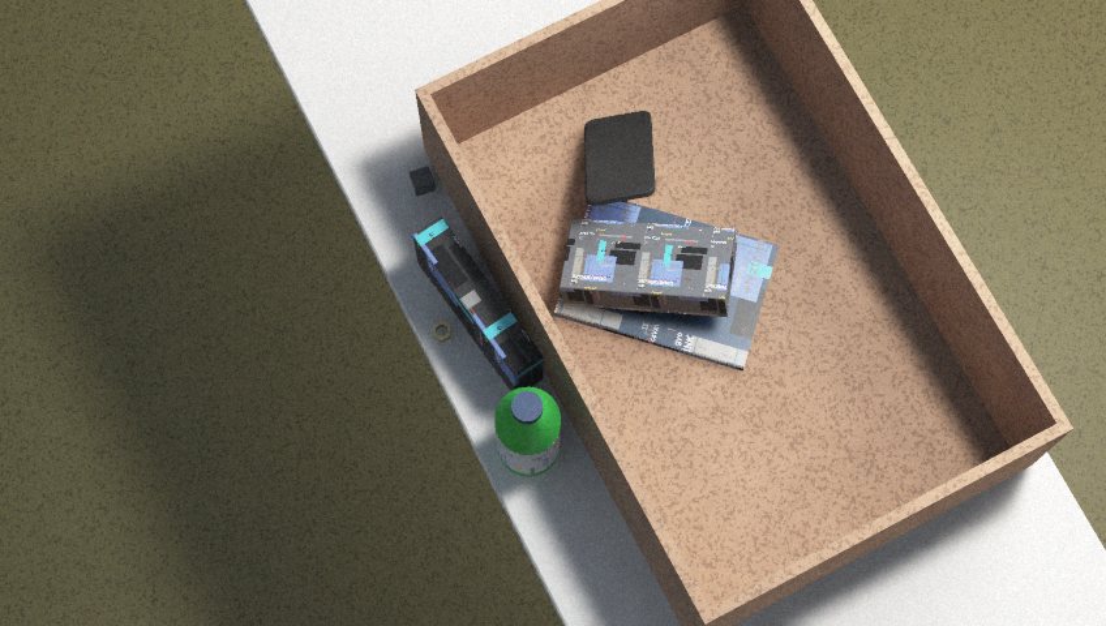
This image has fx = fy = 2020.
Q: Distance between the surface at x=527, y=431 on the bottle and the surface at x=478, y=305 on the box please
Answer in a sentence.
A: From the surface at x=527, y=431 on the bottle to the surface at x=478, y=305 on the box it is 16 centimetres.
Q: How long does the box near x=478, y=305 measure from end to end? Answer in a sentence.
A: The overall length of the box near x=478, y=305 works out to 20 centimetres.
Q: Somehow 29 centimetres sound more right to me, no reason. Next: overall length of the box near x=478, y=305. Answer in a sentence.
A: The true length of the box near x=478, y=305, not its pixel size, is 20 centimetres.
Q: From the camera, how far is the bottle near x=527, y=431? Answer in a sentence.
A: Measured from the camera, the bottle near x=527, y=431 is 194 centimetres away.
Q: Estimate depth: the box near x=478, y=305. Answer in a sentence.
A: The distance from the camera to the box near x=478, y=305 is 202 centimetres.
